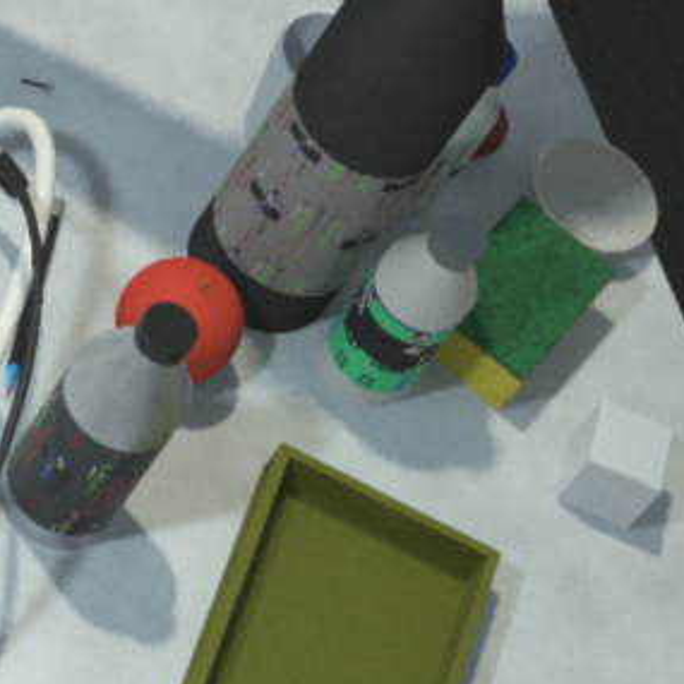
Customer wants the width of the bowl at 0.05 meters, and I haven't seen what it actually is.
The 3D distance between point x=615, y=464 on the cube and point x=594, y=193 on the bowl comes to 0.22 meters.
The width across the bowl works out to 0.08 meters.
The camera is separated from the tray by 2.19 meters.
